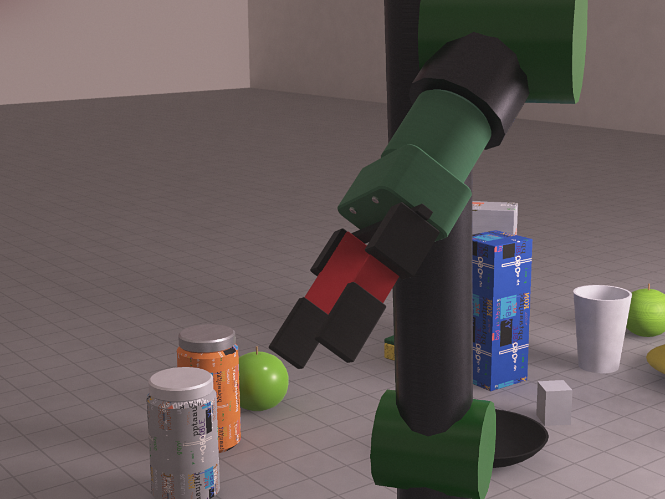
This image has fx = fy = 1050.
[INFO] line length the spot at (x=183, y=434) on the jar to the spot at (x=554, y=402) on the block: 18.6 in
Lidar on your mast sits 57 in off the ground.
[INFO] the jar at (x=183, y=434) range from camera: 41.6 in
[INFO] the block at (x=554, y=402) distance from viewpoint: 50.1 in
